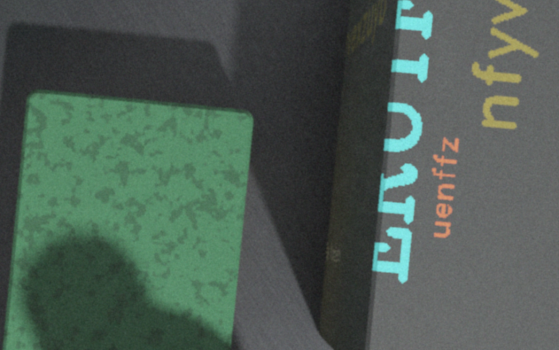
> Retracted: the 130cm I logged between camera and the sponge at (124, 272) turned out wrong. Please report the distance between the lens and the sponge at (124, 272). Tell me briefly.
I'd estimate 23.9cm.
